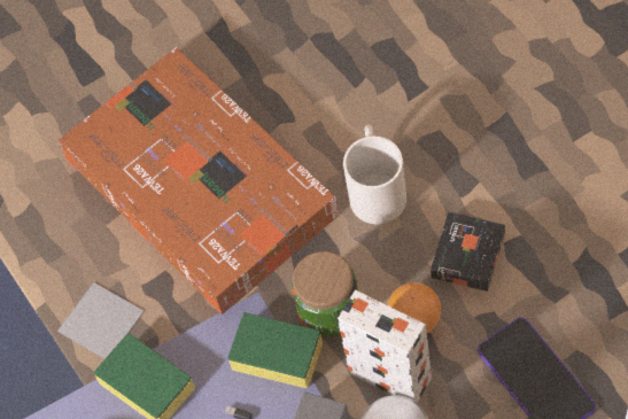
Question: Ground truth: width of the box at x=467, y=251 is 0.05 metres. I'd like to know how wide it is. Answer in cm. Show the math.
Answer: Real span = 5.0 cm (from the question)
There's nothing to calculate: the width is 5.0 cm.
